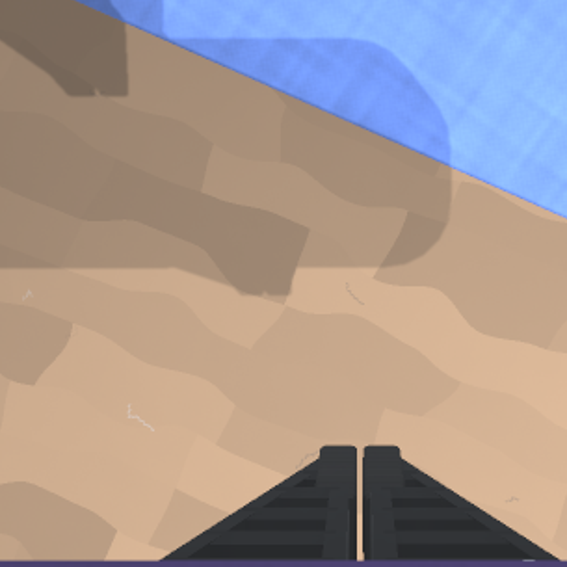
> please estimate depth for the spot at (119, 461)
approx. 0.2 m
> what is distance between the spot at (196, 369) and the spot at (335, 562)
approx. 0.136 m
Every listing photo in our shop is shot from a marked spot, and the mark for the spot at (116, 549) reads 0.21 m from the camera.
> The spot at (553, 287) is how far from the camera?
approx. 0.179 m
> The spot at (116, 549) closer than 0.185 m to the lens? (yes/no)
no
